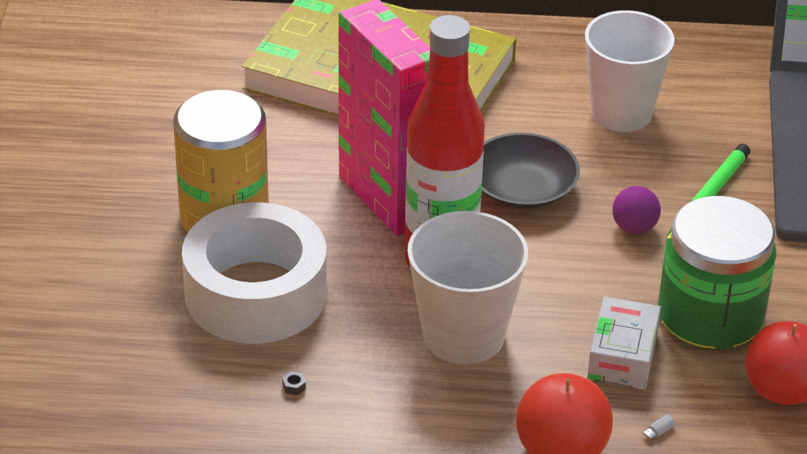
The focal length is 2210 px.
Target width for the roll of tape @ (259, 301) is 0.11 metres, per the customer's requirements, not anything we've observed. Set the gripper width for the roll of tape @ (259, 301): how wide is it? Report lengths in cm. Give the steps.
Depth ≈ 171.9 cm
Edge pixels: (183, 273), (326, 273)
Span in the image = 326 - 183 = 143 px
Physical span = depth × span in the image / focal length = 171.9 × 143 / 2210 = 11.1 cm
